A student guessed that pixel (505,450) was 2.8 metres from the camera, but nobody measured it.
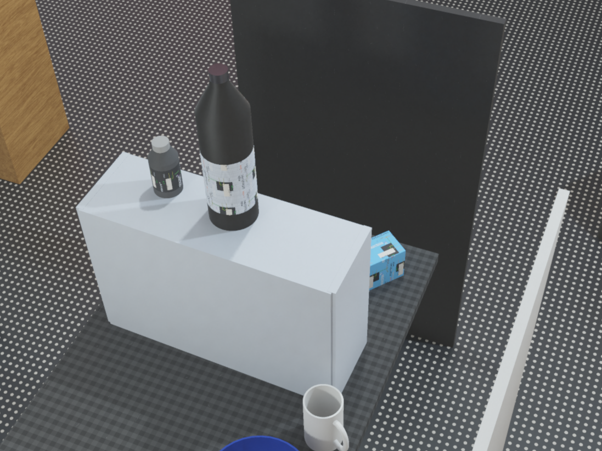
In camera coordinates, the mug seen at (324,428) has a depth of 1.6 metres.
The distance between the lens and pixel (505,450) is 2.5 metres.
